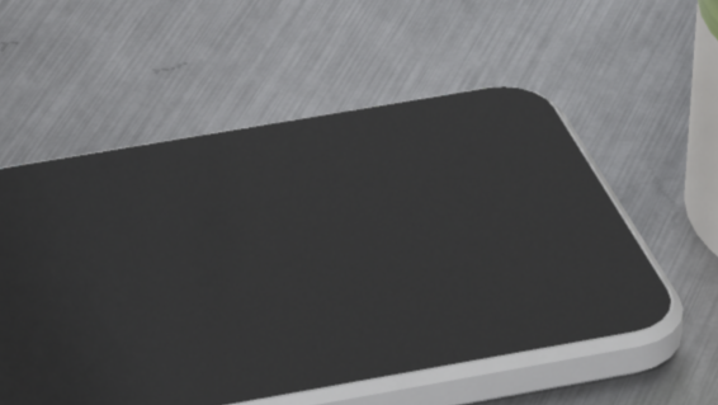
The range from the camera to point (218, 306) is 678 mm.
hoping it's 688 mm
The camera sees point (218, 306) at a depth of 678 mm.
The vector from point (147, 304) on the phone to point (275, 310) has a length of 21 mm.
